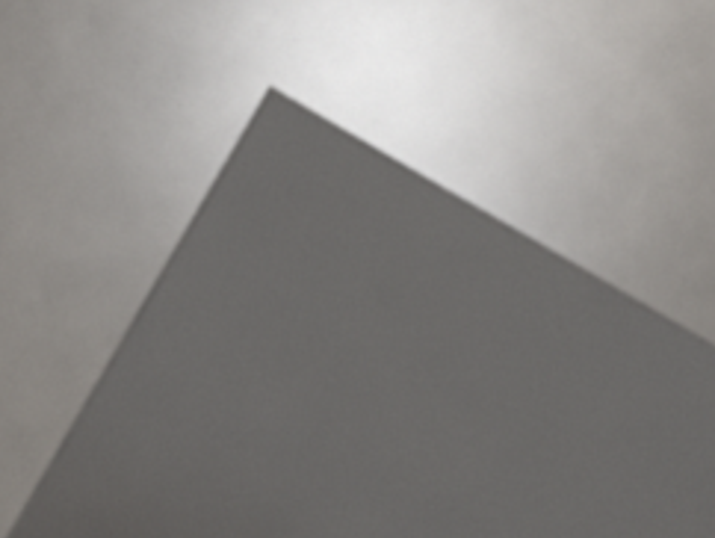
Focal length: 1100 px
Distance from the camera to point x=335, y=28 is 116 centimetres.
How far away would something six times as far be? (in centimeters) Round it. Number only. 696
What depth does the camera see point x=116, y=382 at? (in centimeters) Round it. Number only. 31
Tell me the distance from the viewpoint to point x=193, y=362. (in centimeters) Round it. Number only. 31
